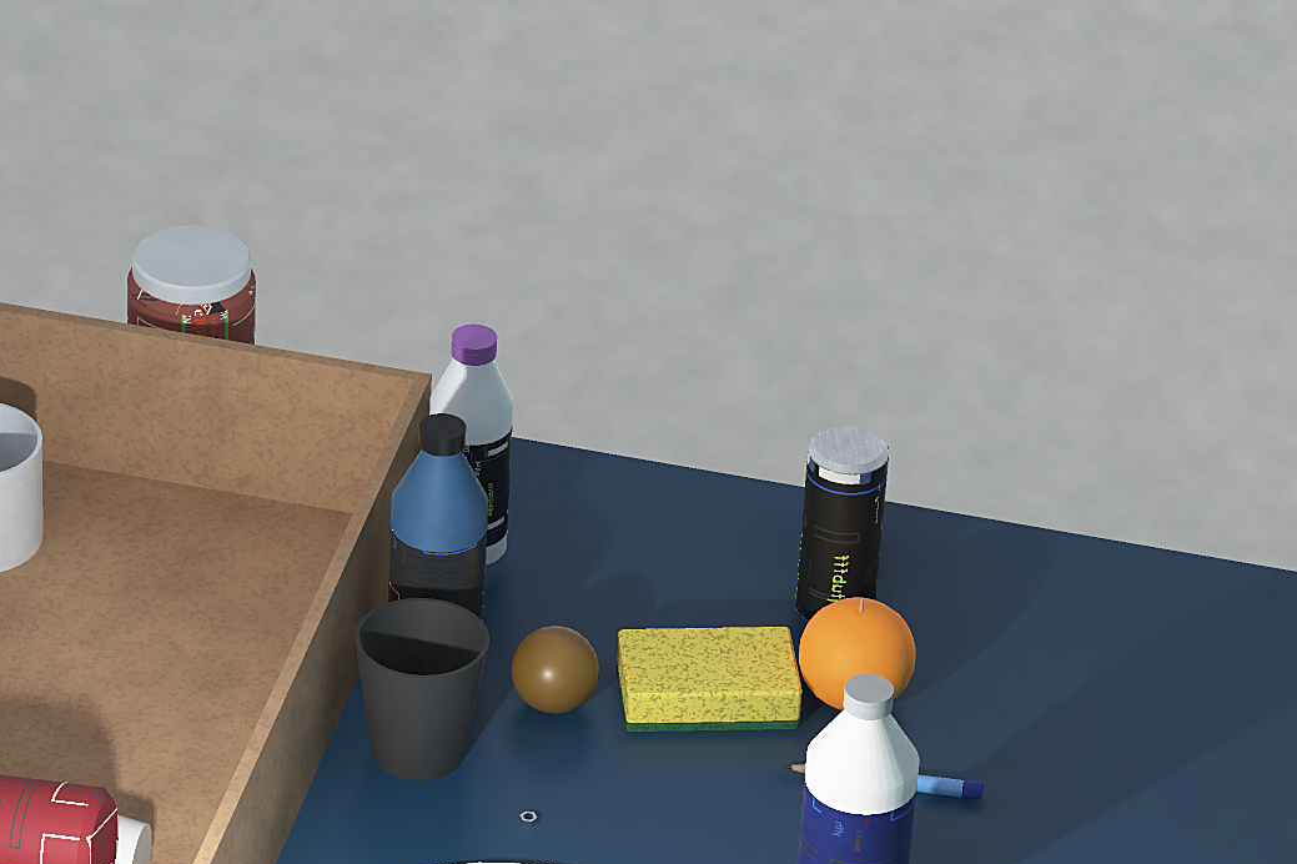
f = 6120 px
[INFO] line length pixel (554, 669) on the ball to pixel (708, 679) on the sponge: 0.3 feet
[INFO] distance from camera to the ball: 12.9 feet
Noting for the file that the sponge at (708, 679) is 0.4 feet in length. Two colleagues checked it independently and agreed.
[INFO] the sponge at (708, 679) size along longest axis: 0.4 feet
